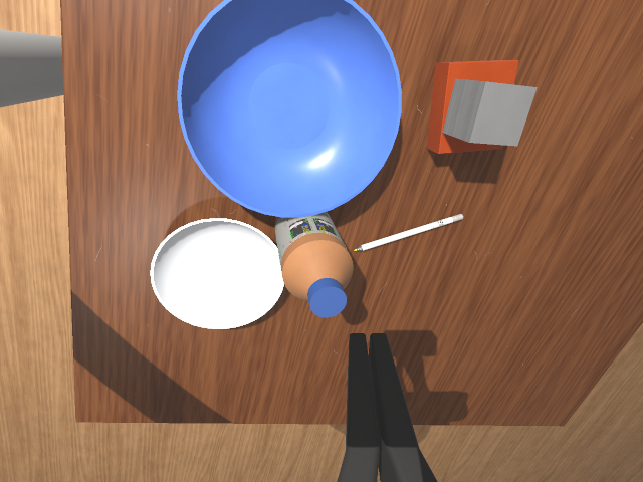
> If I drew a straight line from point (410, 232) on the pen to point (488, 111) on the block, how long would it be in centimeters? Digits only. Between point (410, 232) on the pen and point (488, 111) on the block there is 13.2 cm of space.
13.2
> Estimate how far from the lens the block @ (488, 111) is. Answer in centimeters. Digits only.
24.6
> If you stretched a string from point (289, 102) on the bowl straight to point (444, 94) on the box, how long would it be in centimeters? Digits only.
12
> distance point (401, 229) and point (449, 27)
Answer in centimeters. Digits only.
17.1
